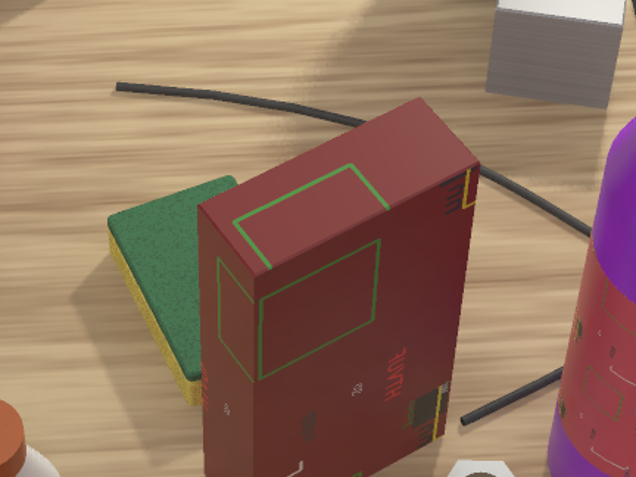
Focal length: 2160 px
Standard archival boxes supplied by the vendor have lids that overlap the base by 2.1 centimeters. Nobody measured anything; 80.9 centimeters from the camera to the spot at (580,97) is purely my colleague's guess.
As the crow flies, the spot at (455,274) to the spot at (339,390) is 6.4 centimeters.
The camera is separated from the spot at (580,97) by 103.1 centimeters.
